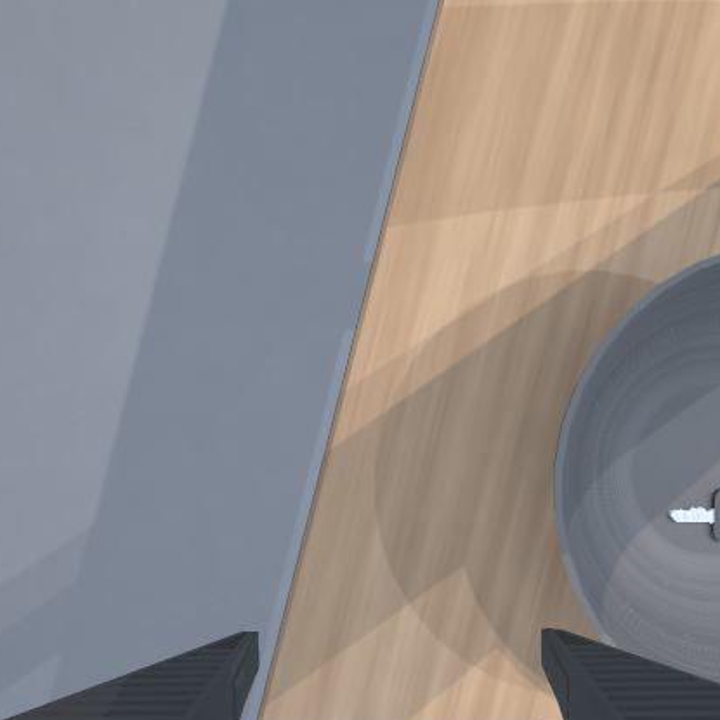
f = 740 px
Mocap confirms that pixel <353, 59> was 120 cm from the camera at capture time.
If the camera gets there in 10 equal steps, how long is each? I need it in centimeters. 12
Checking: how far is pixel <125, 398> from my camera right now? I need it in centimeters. 116.2
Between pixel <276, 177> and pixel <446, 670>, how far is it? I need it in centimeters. 97.4
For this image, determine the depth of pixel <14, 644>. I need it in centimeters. 113.9
